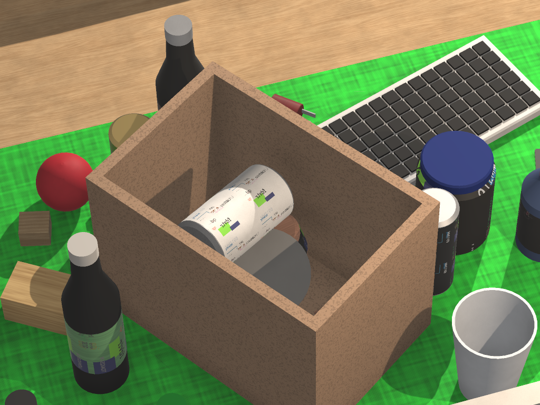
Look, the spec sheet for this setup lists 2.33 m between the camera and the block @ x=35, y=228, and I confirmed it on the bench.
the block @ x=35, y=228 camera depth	2.33 m
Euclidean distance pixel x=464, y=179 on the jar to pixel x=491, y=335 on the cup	0.17 m
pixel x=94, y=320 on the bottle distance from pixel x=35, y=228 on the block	0.25 m
